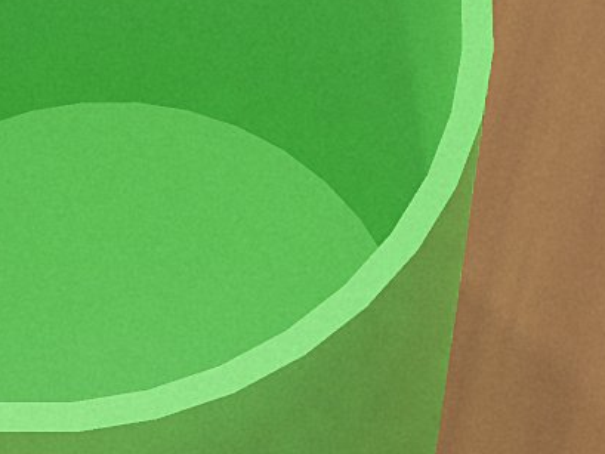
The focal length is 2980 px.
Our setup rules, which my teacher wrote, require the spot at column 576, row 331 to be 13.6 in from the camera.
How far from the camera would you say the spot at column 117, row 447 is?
11.1 in.
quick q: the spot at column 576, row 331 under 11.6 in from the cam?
No.
